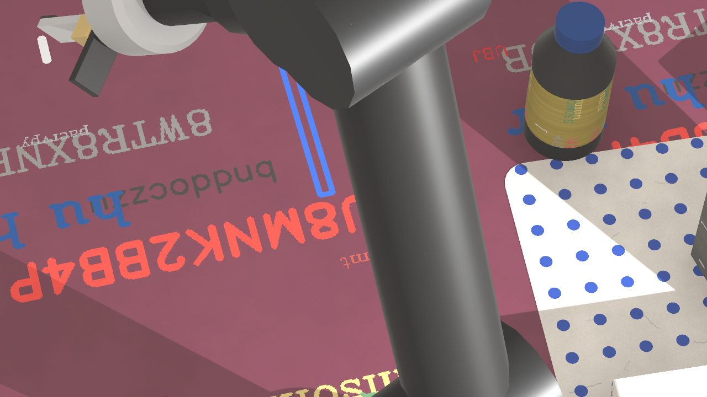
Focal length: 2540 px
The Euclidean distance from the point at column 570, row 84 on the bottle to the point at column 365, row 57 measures 0.456 m.
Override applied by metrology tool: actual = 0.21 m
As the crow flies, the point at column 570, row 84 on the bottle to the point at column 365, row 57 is 0.21 m.
